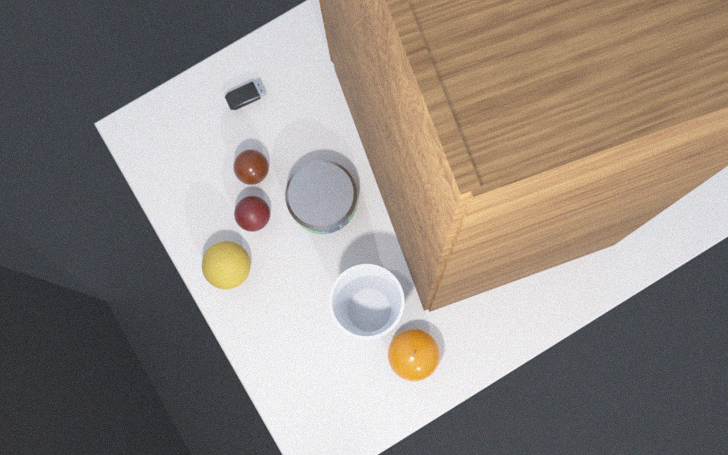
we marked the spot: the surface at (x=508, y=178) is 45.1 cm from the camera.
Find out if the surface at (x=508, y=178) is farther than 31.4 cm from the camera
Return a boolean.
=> True
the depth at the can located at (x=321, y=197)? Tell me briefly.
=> The distance from the camera to the can located at (x=321, y=197) is 104.8 cm.
